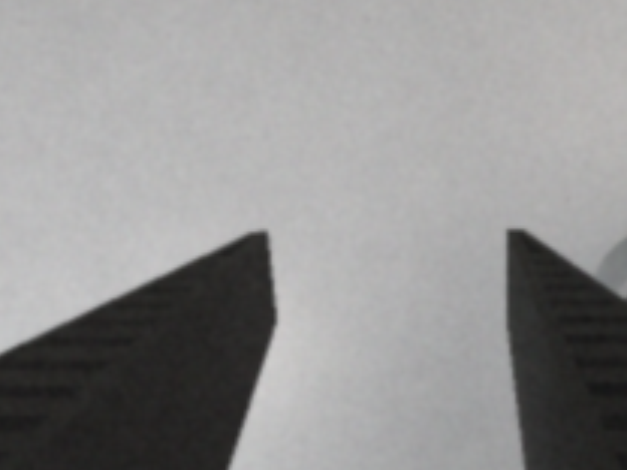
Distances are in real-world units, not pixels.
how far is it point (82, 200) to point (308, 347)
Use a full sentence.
The vector from point (82, 200) to point (308, 347) has a length of 15.8 cm.

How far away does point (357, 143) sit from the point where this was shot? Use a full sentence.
The distance from the camera to point (357, 143) is 28.8 cm.

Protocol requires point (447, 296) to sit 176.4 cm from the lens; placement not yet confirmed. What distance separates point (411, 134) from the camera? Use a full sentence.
The depth at point (411, 134) is 27.5 cm.

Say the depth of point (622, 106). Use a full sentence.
The z-distance from the camera to point (622, 106) is 23.1 cm.

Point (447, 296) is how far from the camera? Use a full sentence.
Seen from the camera, point (447, 296) lies at a depth of 27.4 cm.

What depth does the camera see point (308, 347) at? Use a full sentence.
The depth of point (308, 347) is 30.8 cm.

